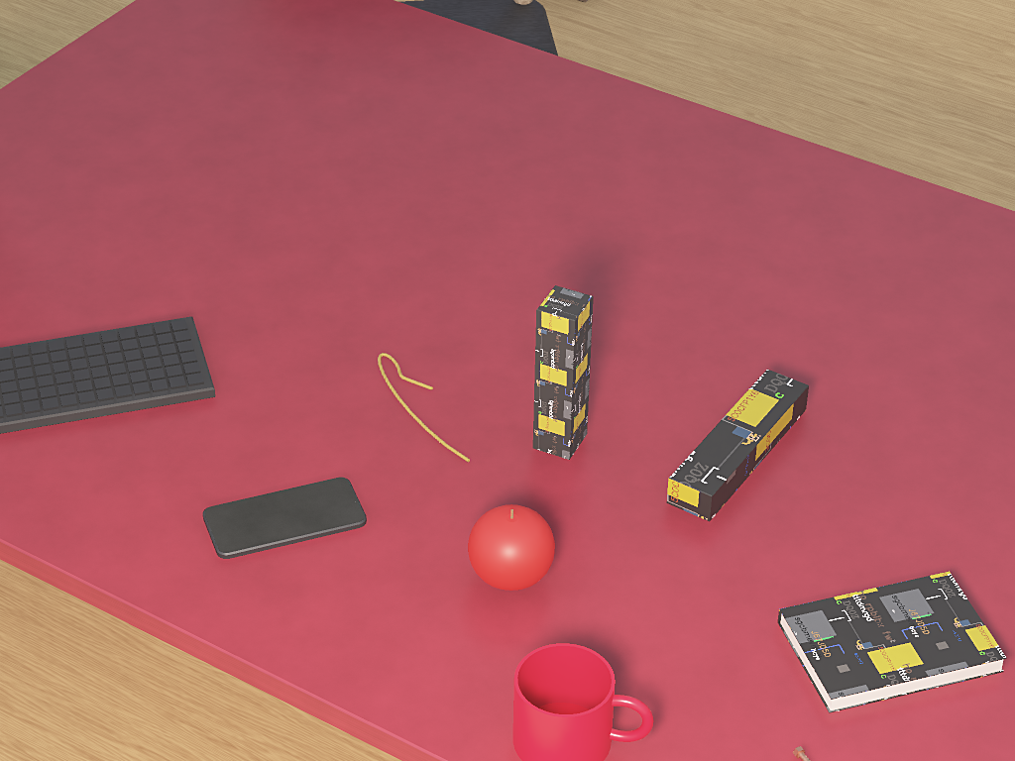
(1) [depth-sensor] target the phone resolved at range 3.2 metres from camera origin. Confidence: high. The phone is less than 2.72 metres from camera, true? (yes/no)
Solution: No.
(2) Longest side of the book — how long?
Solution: 0.25 metres.
